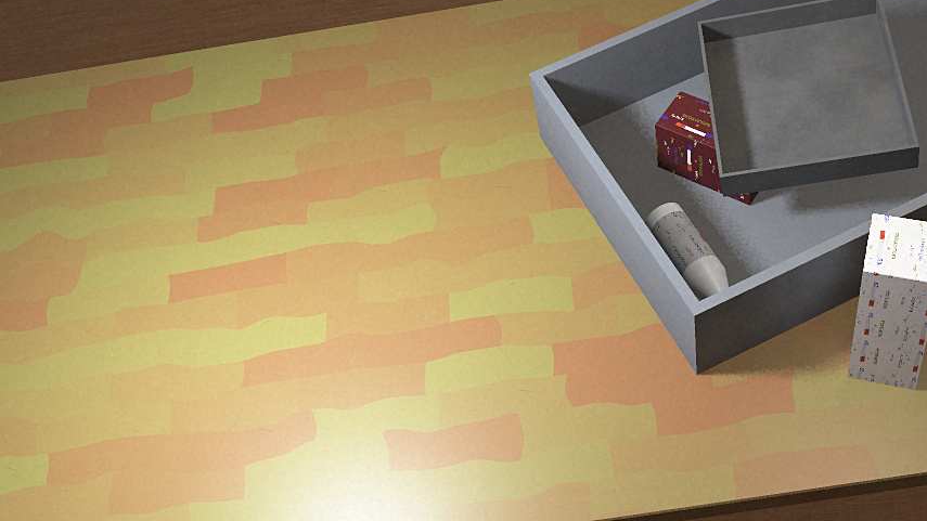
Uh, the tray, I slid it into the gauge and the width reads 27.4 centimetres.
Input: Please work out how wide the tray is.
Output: It's 27.4 centimetres, as stated.
